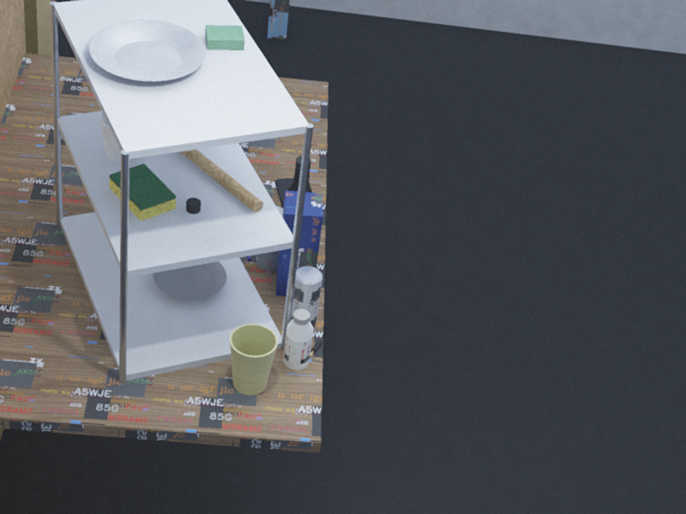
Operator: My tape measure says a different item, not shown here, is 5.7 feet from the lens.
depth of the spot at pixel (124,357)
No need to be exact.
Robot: 8 feet
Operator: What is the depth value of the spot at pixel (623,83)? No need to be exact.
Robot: 17 feet
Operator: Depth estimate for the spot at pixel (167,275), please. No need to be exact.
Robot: 9 feet
